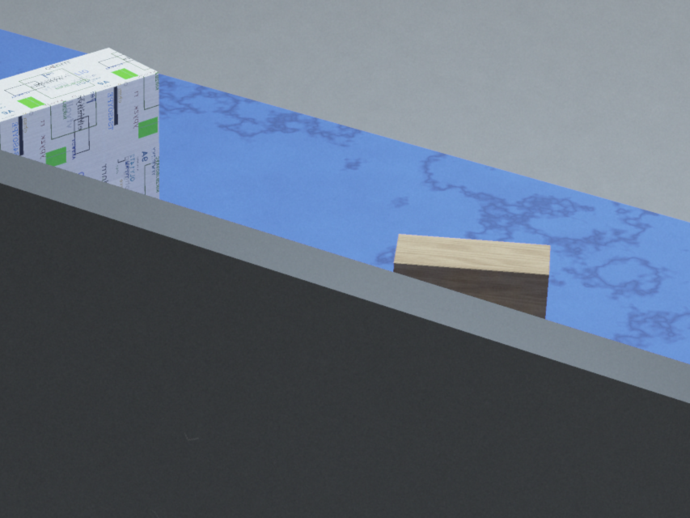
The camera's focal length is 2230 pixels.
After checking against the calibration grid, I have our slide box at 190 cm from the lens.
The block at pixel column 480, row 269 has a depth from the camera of 119 cm.
